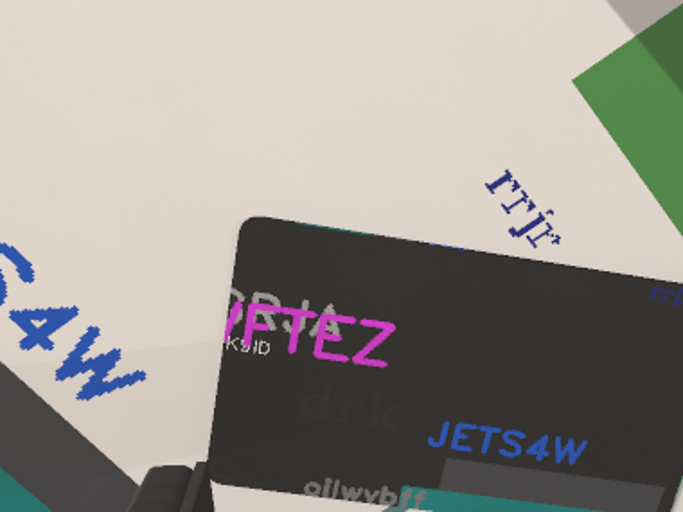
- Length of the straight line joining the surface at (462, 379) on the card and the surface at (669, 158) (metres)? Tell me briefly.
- Straight line: 0.052 metres.
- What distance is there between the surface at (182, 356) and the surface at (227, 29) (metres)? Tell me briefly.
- Around 0.058 metres.
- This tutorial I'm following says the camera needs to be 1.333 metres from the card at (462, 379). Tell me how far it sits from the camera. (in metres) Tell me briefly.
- Depth: 0.178 metres.
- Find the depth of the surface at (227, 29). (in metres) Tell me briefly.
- The surface at (227, 29) sits about 0.152 metres away.
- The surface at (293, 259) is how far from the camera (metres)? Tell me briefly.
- Estimated at 0.168 metres.
